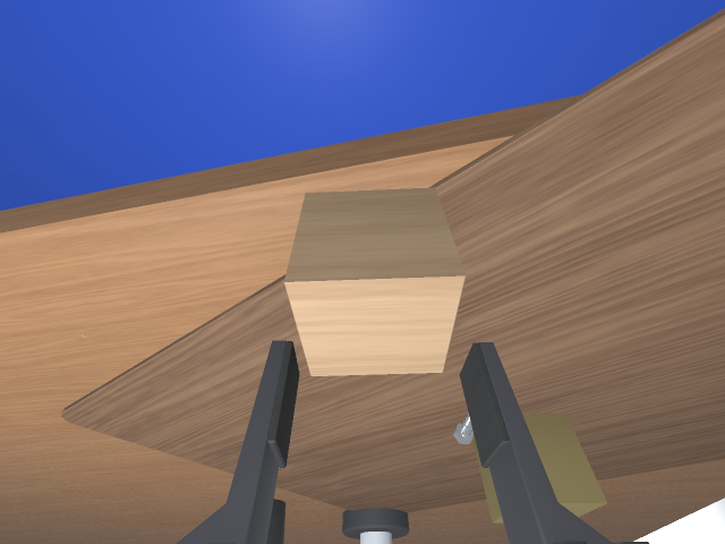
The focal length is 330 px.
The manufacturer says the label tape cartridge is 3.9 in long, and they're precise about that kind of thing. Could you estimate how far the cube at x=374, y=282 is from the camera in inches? about 3.2 in
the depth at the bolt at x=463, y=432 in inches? about 9.3 in
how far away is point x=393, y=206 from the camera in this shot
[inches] about 4.2 in
